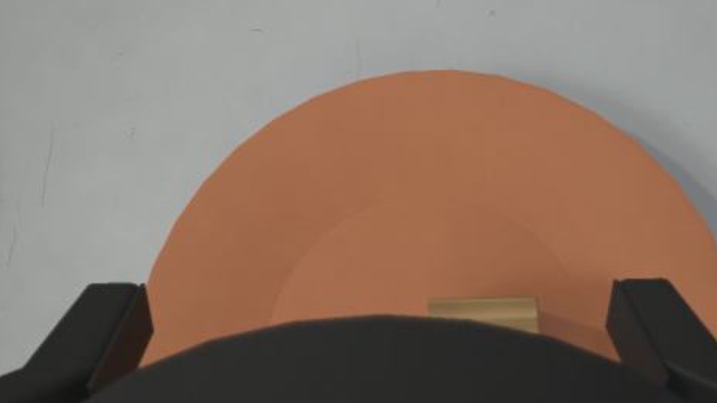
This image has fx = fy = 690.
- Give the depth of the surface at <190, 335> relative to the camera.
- 0.279 m
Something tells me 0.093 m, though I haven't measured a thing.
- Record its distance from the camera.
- 0.279 m
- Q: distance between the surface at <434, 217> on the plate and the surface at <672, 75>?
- 0.113 m
